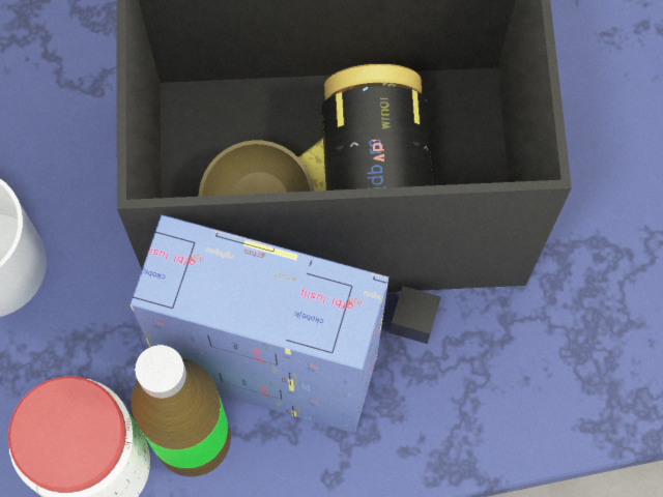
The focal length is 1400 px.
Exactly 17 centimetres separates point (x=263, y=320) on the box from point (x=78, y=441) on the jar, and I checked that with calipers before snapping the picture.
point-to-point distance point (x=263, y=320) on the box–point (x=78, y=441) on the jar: 17 centimetres.
